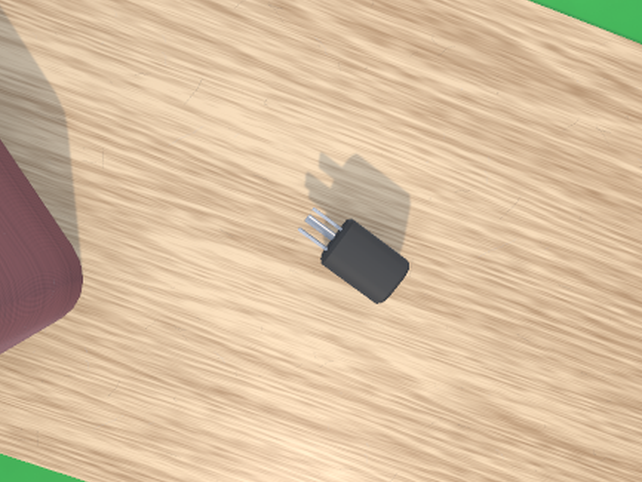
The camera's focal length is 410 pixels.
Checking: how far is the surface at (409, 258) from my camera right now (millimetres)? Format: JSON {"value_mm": 240}
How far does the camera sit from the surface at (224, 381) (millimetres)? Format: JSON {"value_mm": 250}
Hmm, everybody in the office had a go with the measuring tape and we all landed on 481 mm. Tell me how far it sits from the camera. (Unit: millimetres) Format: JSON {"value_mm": 481}
